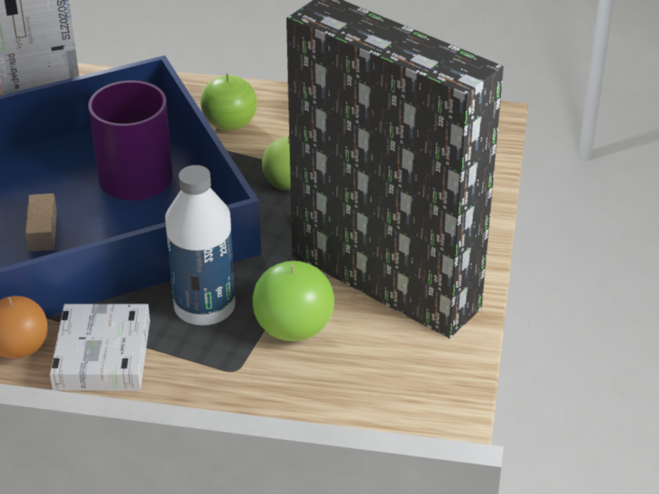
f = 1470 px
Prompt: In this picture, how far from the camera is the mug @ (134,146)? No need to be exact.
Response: 160 centimeters

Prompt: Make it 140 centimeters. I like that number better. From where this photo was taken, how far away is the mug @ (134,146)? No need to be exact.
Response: 160 centimeters

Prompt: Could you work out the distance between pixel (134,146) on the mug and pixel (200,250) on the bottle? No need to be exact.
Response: 22 centimeters

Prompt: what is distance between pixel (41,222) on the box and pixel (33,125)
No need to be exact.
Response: 18 centimeters

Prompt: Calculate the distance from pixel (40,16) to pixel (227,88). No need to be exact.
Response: 24 centimeters

